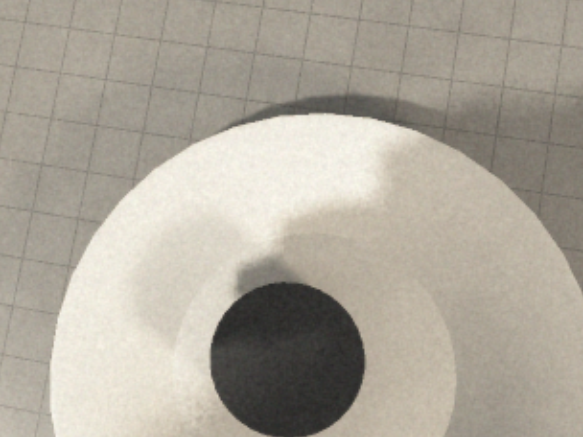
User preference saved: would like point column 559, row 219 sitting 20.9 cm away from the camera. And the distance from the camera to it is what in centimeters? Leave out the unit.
21.8
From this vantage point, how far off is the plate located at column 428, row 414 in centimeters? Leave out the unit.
20.1
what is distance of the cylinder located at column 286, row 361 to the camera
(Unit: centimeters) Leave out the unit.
17.2
